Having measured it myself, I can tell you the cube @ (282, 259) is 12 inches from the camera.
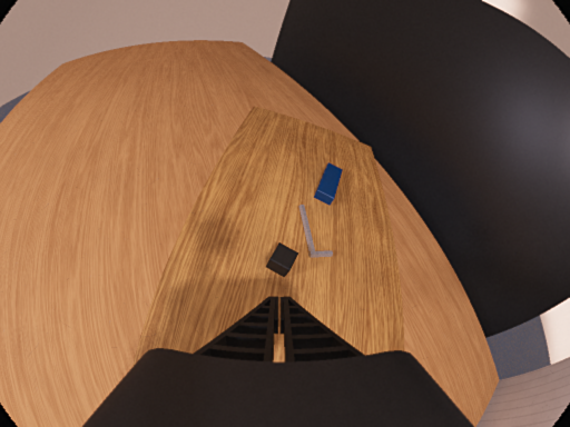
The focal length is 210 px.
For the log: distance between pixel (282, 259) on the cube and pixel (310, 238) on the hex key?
approximately 3.3 inches
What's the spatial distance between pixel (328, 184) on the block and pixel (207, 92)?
approximately 21.3 inches
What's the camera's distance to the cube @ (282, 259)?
12 inches
